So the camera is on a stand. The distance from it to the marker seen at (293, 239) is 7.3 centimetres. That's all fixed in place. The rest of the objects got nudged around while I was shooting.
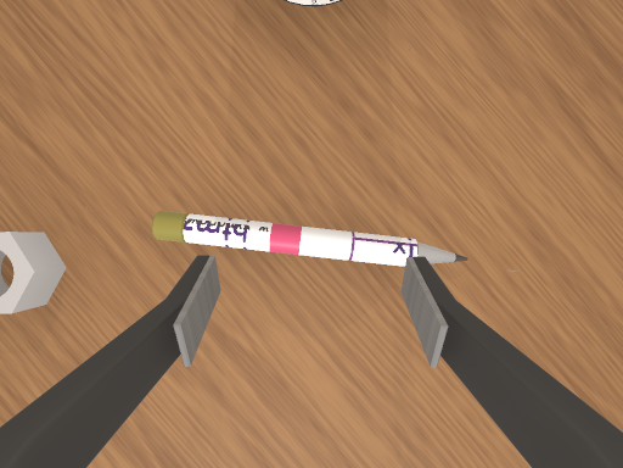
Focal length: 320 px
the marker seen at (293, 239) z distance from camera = 7.3 centimetres
